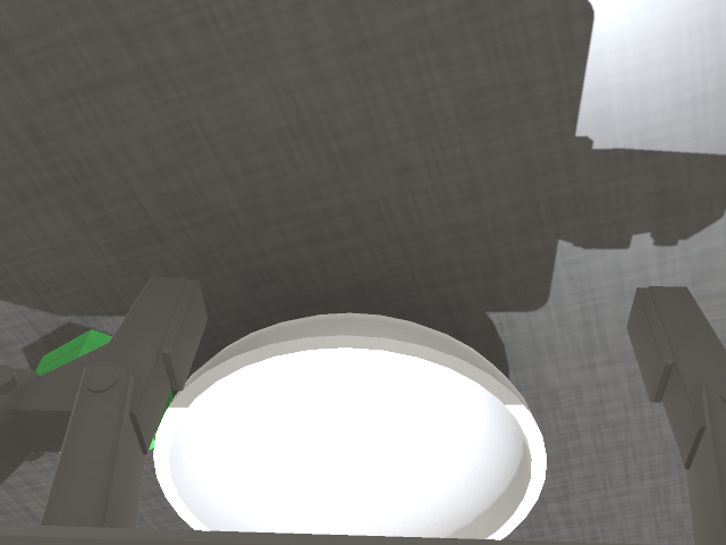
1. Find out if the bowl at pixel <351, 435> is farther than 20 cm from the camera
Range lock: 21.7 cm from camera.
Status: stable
yes
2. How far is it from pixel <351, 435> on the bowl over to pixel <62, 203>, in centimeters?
10.1
